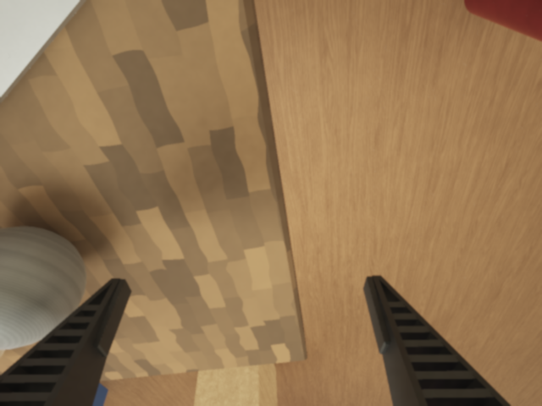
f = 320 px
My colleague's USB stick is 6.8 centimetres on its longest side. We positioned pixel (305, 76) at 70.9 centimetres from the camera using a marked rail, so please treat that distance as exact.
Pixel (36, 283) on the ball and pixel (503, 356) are 220.4 centimetres apart.
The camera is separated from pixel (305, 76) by 70.9 centimetres.
